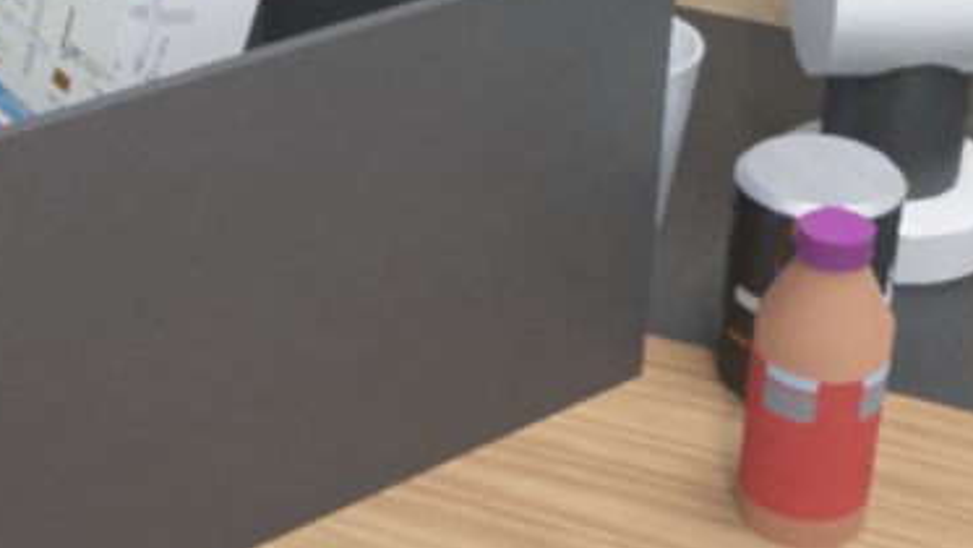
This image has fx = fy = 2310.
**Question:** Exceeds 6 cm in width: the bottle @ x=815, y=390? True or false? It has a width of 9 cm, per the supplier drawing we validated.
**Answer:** True.

